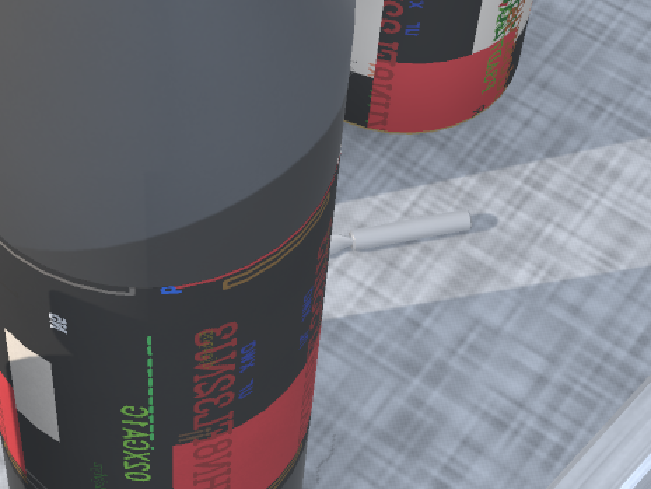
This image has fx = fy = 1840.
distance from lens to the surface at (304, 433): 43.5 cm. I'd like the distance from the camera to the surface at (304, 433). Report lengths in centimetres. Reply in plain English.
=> The depth of the surface at (304, 433) is 43.5 centimeters.
